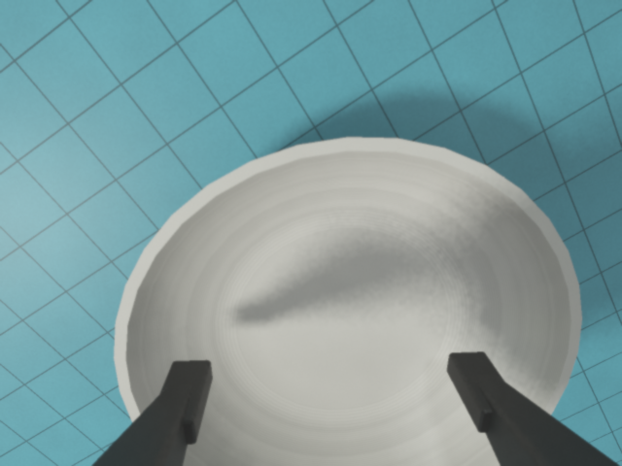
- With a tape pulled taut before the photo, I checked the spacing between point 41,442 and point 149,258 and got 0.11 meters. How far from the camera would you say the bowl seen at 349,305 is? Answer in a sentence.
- The camera sees the bowl seen at 349,305 at a depth of 0.135 meters.
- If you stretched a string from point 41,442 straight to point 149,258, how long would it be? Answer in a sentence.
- The 3D distance between point 41,442 and point 149,258 comes to 0.11 meters.
